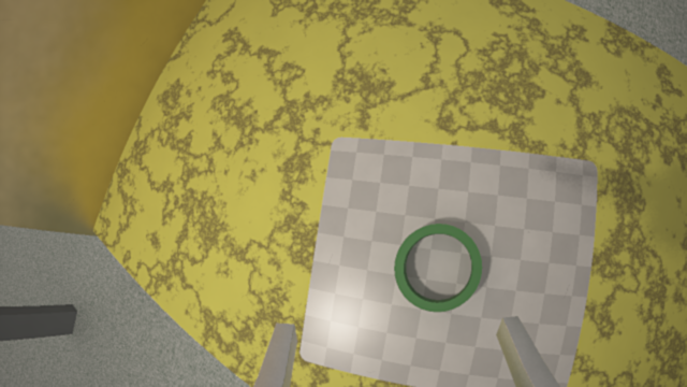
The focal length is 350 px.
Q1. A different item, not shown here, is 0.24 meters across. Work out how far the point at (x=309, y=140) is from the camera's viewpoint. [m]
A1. The camera is 0.458 m from the point at (x=309, y=140).

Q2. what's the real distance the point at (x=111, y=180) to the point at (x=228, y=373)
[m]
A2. About 1.227 m apart.

